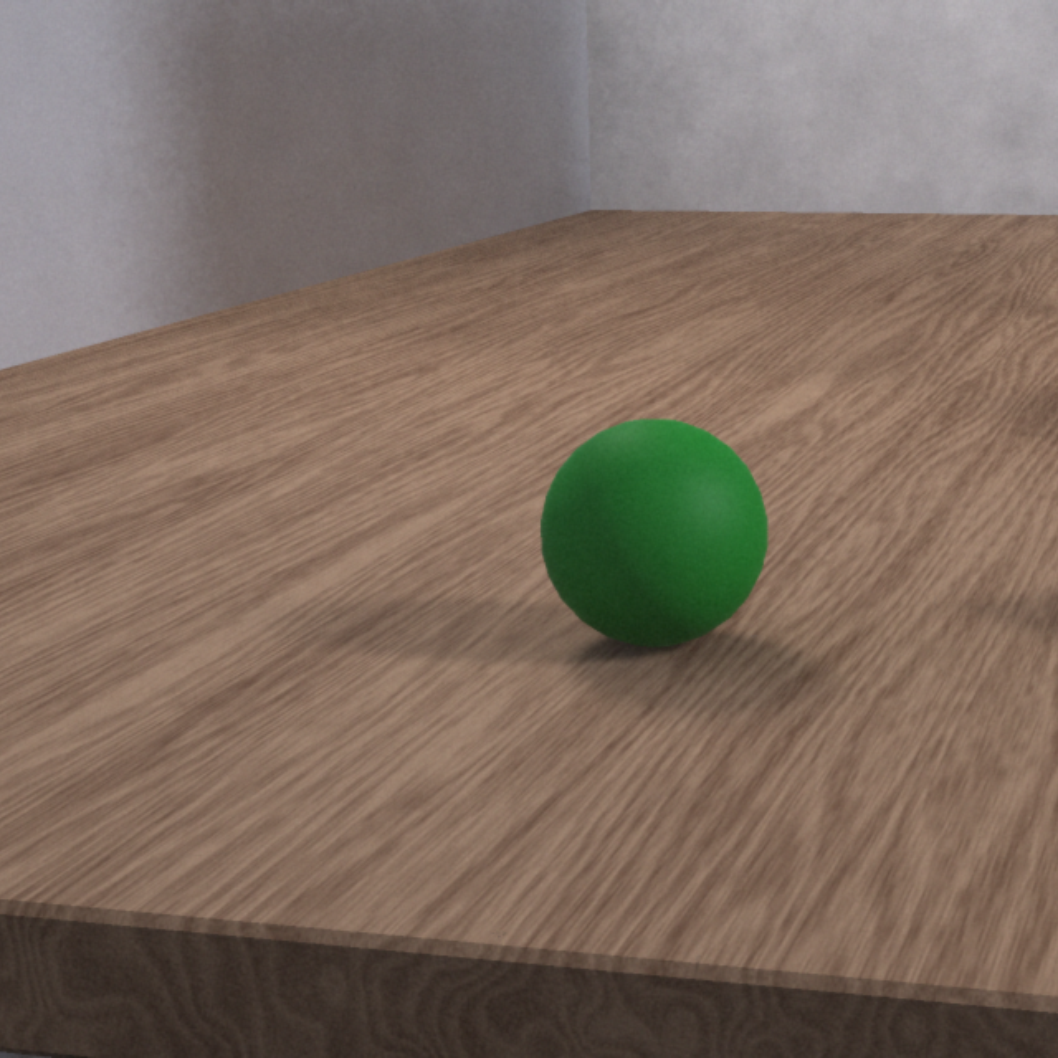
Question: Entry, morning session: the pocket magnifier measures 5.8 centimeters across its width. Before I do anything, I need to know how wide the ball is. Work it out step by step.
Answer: Depth ≈ 55.8 cm
Opposite edges: (541, 532), (767, 532)
Span in the image = 767 − 541 = 226 px
Focal length ≈ 2290 px
Real span = depth × span in the image / focal length = 55.8 × 226 / 2290 = 5.5 cm
